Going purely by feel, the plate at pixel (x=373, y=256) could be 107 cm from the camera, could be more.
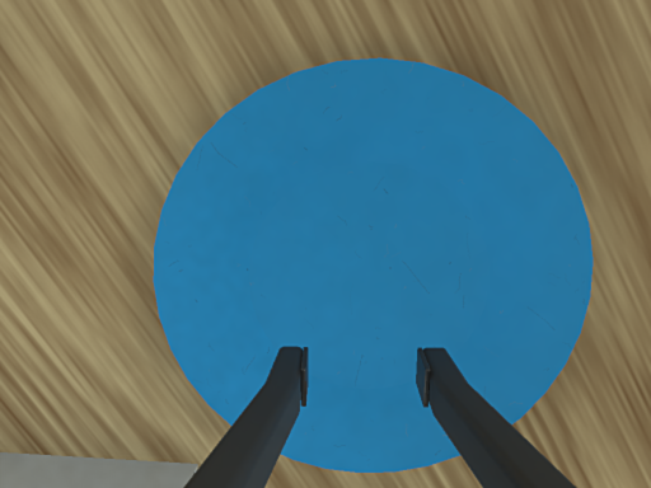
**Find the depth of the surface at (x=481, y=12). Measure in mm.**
234mm.

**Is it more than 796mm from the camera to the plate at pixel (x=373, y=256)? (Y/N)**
N.

